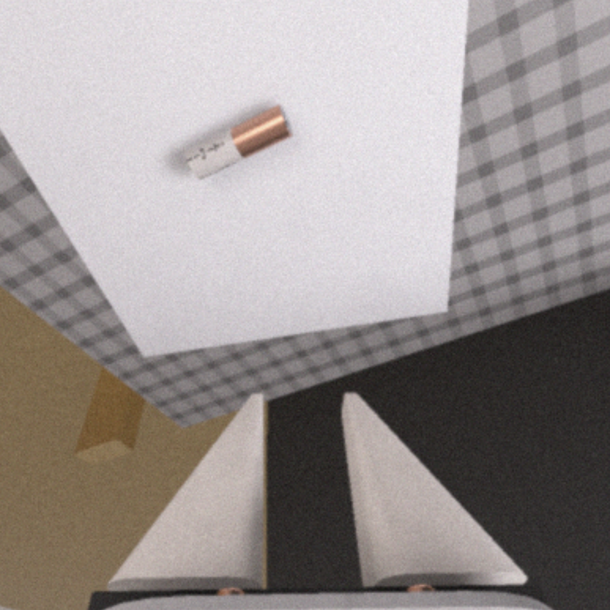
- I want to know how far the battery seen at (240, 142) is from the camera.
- 0.3 m
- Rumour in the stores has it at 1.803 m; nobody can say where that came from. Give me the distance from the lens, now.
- 0.3 m
